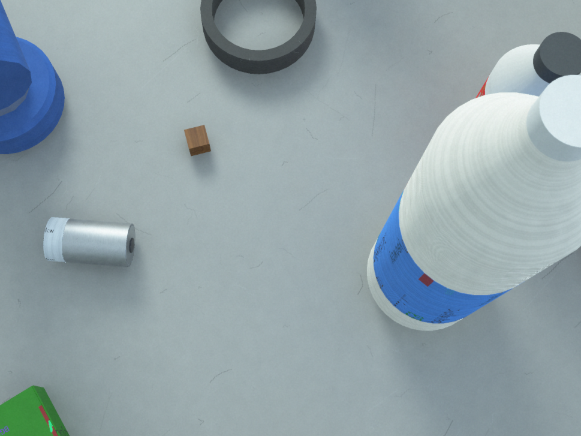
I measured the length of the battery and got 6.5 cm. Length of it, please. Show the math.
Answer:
Actual size ≈ 6.5 cm (as stated)
So the length is 6.5 cm.
